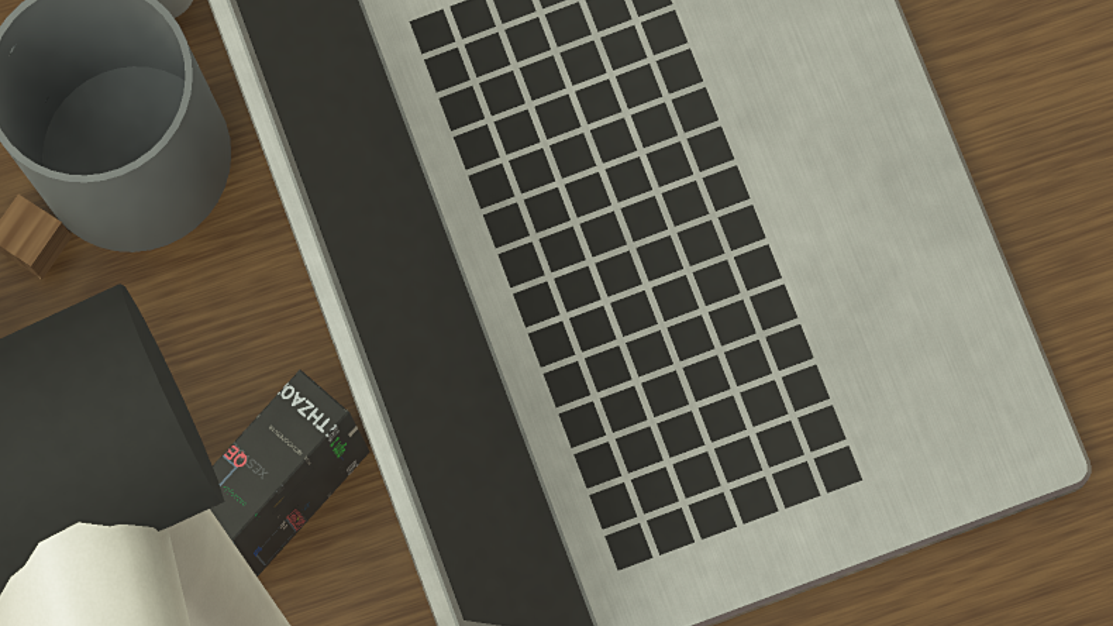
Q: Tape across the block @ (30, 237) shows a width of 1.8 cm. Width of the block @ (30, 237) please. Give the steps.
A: Physical size = 1.8 cm, as given
No estimate is needed, so the answer is 1.8 cm.
